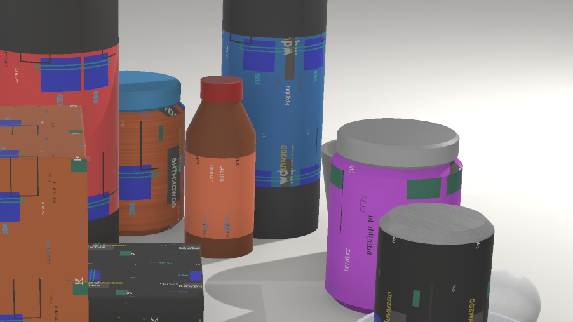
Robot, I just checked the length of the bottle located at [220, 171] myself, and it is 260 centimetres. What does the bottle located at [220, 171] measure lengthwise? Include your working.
260 centimetres can't be right, so I'll go by the picture.
Depth ≈ 101.5 cm
Opposite edges: (218, 258), (221, 75)
Size in pixels = √((221 − 218)² + (258 − 75)²) = 183 px
Focal length ≈ 1440 px
True size = depth × size in pixels ÷ focal length = 101.5 × 183 ÷ 1440 = 12.9 cm
